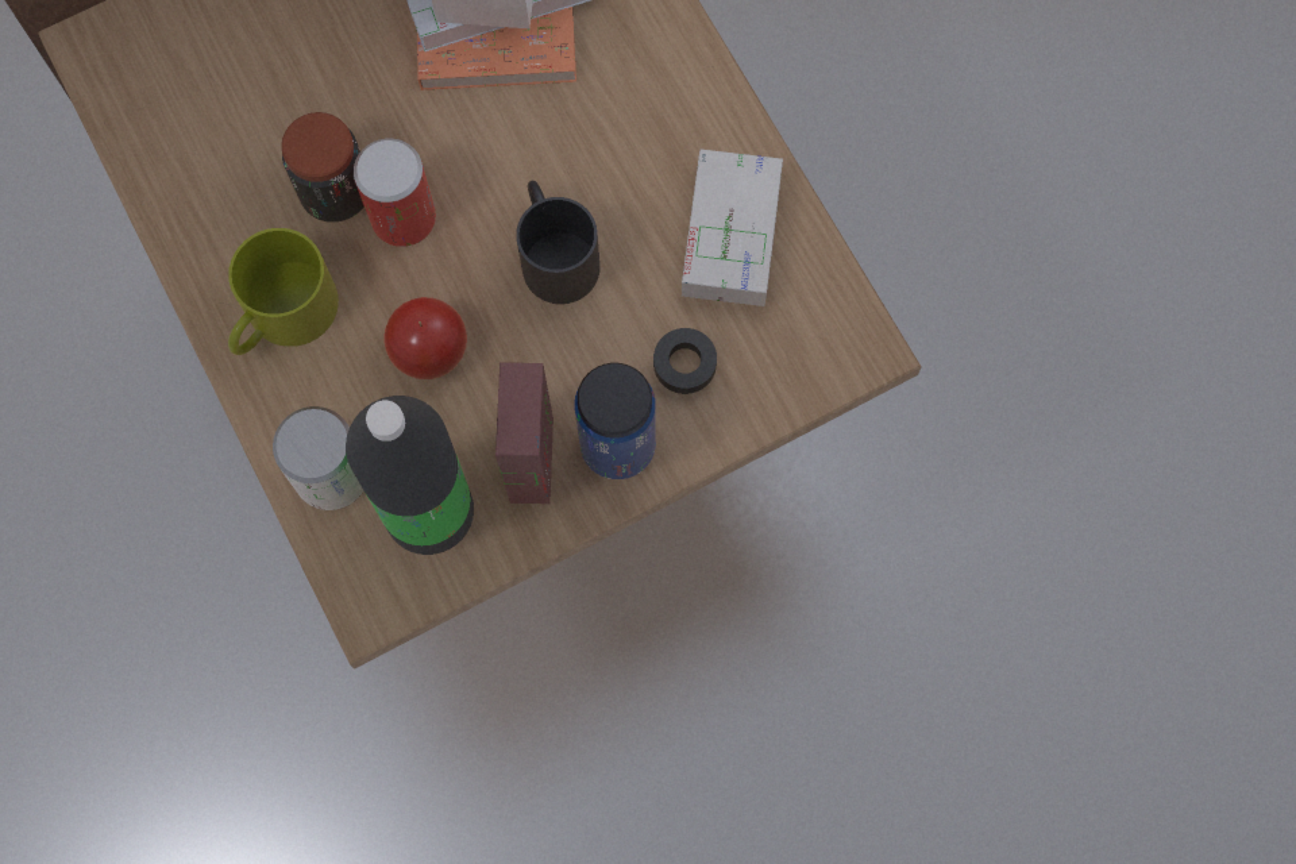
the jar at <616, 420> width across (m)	0.07
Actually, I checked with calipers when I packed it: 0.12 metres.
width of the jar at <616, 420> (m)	0.12
